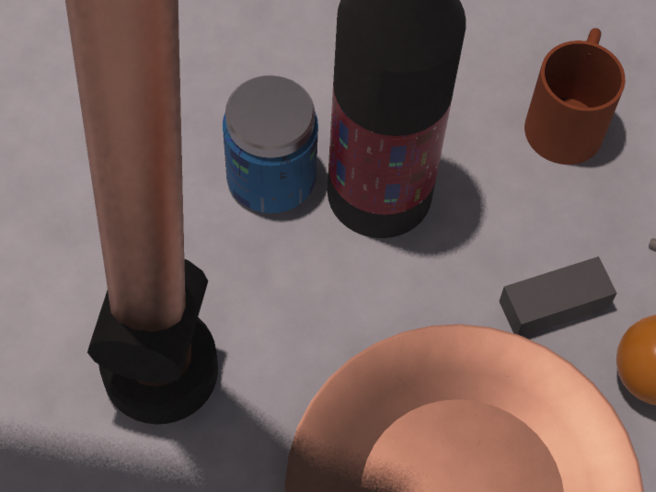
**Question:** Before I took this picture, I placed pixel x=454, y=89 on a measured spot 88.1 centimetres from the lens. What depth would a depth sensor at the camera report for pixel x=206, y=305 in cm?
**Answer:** 80.1 centimetres

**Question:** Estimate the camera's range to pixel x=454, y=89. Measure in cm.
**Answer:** 88.1 centimetres

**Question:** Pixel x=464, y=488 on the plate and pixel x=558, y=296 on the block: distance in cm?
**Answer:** 13 centimetres

